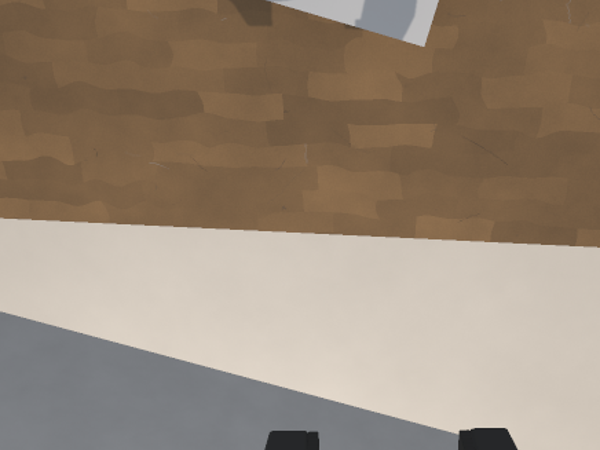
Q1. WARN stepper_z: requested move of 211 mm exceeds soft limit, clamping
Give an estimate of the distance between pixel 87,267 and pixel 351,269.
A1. Around 157 mm.

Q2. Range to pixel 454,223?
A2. Around 386 mm.

